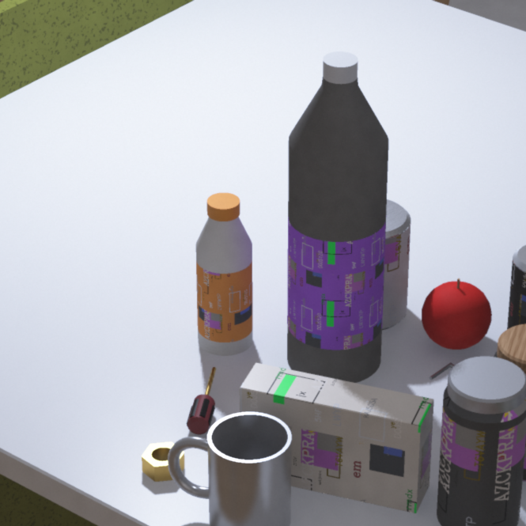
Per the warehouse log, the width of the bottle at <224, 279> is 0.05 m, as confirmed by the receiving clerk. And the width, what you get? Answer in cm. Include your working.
Real size = 5.0 cm (as stated)
There's nothing to calculate: the width is 5.0 cm.
